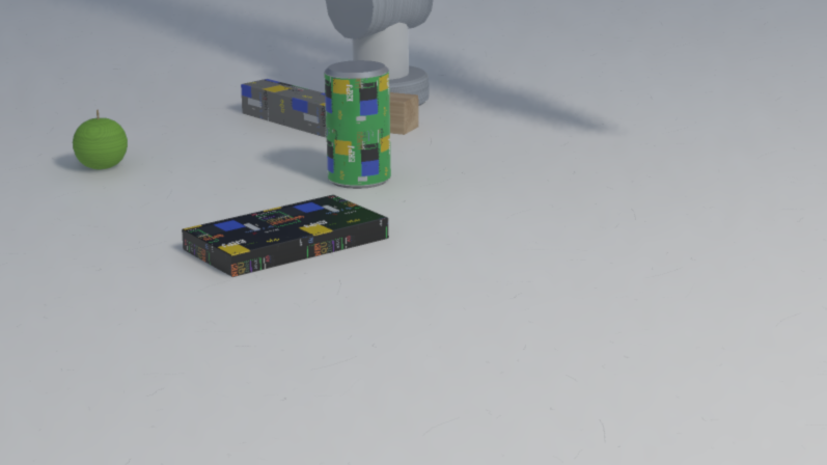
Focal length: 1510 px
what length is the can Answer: 0.13 meters.
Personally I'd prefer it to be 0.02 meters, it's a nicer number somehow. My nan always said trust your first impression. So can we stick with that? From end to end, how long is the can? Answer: 0.13 meters.
